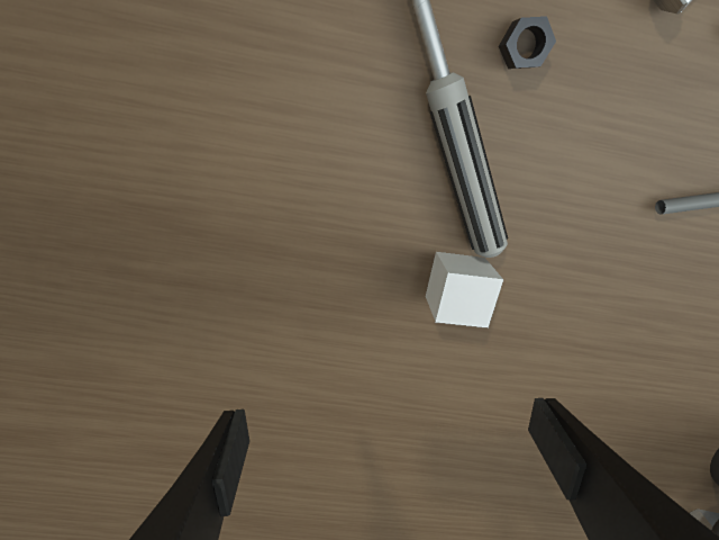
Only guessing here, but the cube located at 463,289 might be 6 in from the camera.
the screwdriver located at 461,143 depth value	6 in
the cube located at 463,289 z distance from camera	7 in
